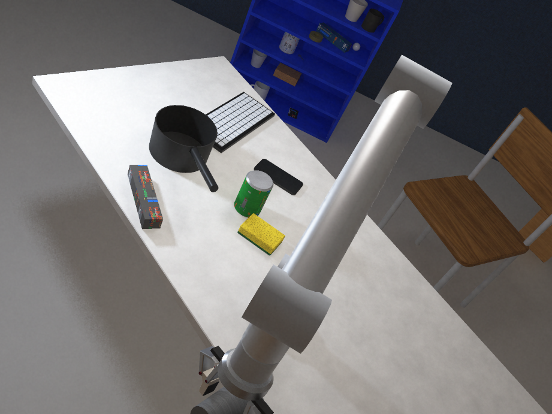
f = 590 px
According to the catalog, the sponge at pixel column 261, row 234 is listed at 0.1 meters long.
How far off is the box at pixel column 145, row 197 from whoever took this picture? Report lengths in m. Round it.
1.3
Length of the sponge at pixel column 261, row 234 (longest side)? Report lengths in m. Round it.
0.1
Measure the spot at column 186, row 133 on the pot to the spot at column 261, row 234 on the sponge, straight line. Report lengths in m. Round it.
0.4
